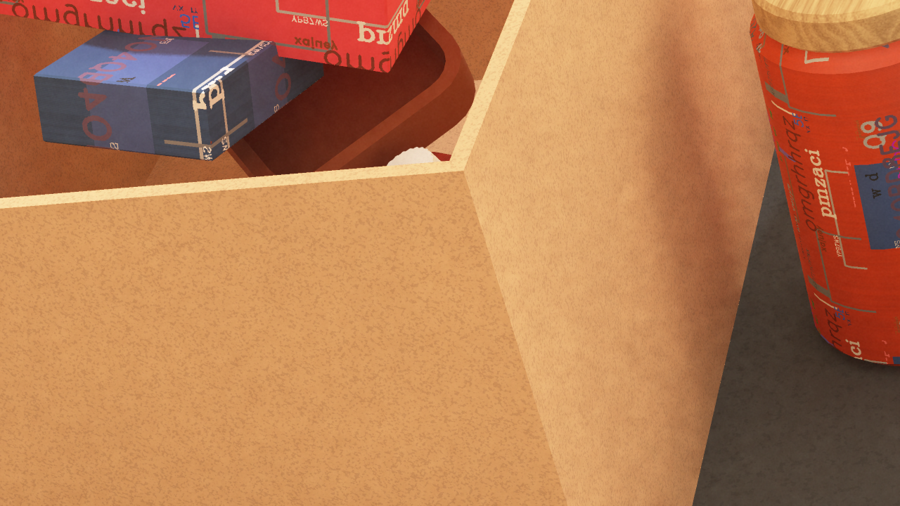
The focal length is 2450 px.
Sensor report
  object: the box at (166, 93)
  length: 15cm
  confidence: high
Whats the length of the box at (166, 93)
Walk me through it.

Actual size ≈ 15.0 cm (as stated)
Answer: 15.0 cm
